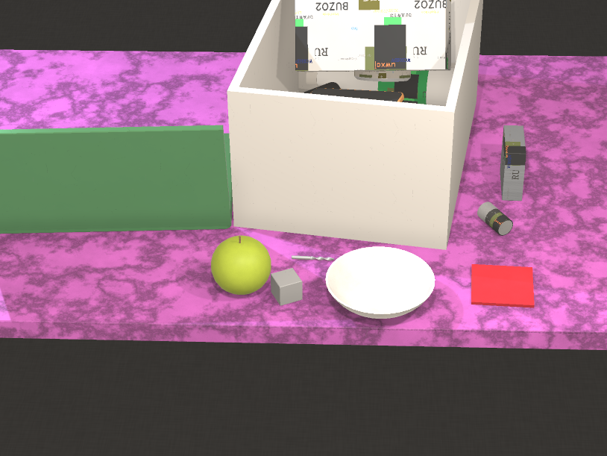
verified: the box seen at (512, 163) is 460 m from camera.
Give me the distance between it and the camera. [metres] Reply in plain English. That 460 m doesn't fit this picture. I'd estimate 1.97 m.
